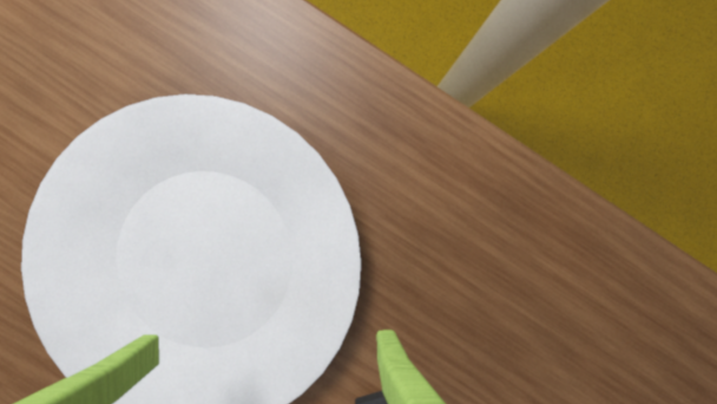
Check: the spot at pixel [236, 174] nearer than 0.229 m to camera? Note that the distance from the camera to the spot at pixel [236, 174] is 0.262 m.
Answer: No.
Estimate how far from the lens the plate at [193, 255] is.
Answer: About 0.265 m.
